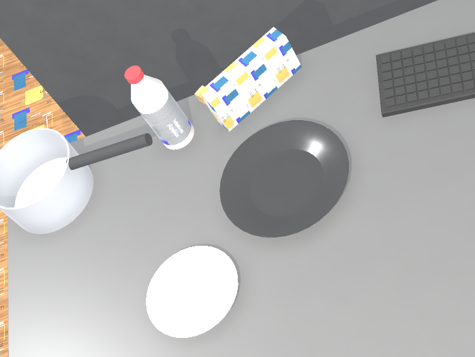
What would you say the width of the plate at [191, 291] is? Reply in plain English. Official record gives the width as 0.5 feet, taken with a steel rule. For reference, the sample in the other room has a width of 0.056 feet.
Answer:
You said it's 0.5 feet.
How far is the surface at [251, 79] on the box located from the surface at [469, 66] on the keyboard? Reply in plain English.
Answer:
1.2 feet
